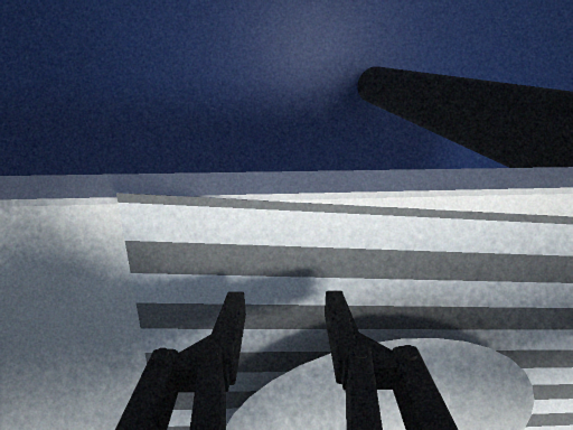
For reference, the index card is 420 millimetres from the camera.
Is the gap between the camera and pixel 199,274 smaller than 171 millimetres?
Yes.

